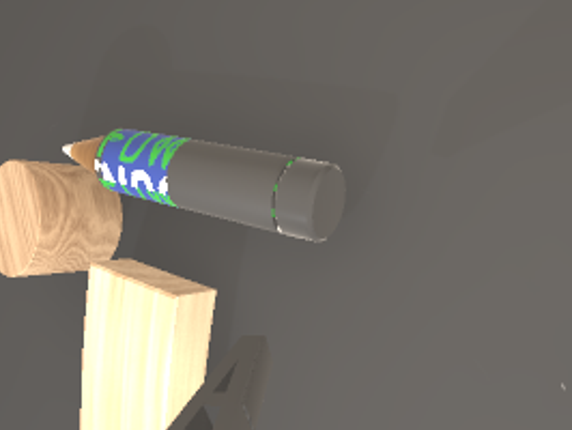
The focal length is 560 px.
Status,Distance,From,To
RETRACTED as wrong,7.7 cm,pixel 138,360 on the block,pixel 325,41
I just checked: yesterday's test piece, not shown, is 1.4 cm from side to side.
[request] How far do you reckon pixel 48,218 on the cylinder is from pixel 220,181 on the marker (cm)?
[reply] ~5.5 centimetres
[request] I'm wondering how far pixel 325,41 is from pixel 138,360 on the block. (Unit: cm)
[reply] ~9.9 centimetres
